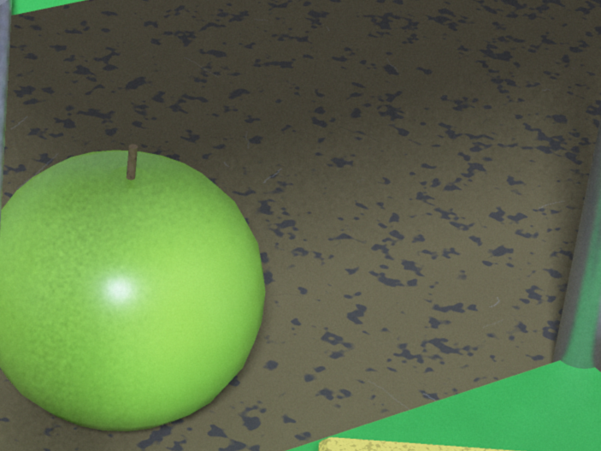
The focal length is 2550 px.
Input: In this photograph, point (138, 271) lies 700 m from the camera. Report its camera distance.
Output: About 695 mm, going by the photo. Is 700 m a typo?
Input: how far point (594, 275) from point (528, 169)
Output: 135 mm
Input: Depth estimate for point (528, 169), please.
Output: 891 mm
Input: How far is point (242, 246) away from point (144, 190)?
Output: 32 mm
